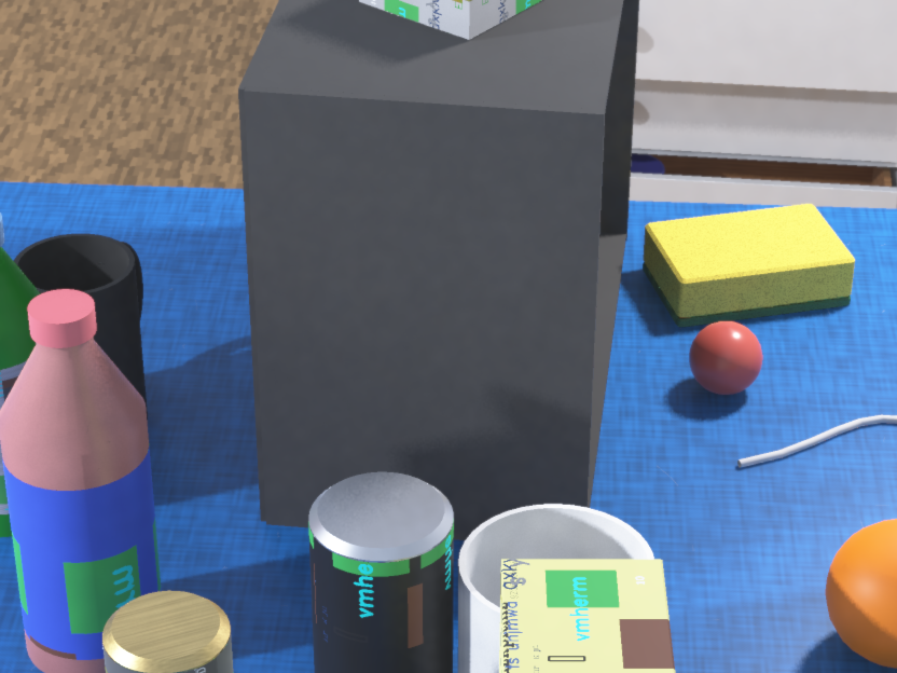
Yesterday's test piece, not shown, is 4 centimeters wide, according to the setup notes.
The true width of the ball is 4 centimeters.
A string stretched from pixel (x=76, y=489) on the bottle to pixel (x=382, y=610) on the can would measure 15 centimeters.
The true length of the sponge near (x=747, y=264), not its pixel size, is 13 centimeters.
